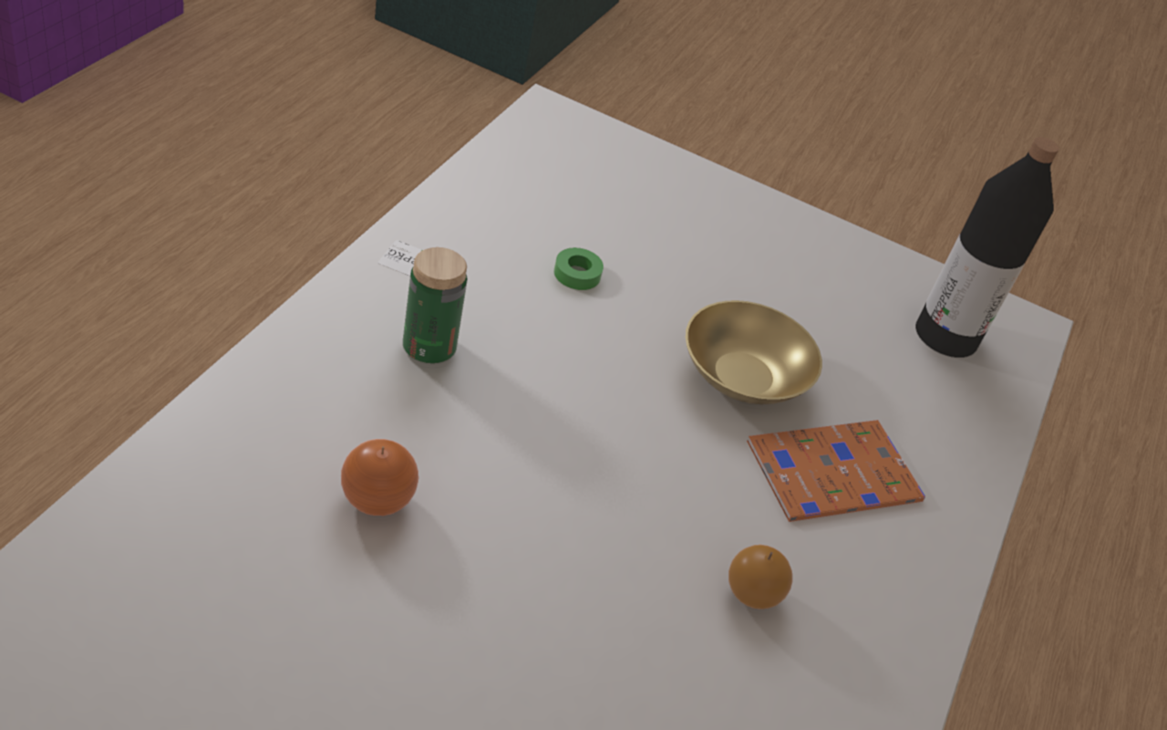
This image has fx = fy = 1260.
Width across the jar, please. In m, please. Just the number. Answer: 0.06
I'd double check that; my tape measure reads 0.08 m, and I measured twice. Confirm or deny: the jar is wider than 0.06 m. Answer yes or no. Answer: Yes.
